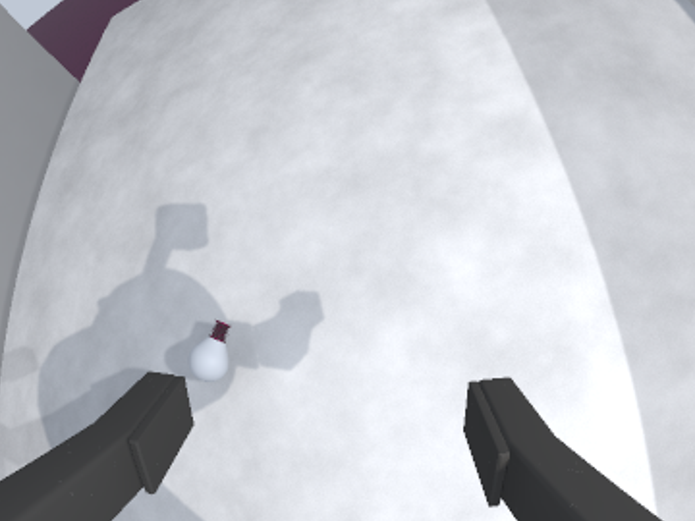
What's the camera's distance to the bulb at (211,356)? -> Approximately 262 mm.
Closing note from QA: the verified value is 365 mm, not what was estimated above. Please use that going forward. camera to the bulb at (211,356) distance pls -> The stated value is 365 mm.
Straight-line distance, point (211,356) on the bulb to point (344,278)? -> I get 133 mm.
